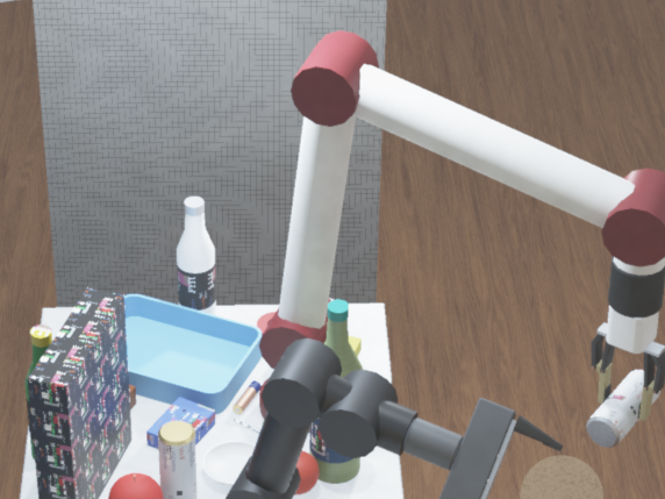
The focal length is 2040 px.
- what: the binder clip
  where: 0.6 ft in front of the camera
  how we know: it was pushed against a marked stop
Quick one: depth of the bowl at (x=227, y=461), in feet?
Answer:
10 ft
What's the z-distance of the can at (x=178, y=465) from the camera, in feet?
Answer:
9.5 ft
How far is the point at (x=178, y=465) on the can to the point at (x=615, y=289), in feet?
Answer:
2.2 ft
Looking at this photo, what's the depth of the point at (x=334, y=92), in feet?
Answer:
8.9 ft
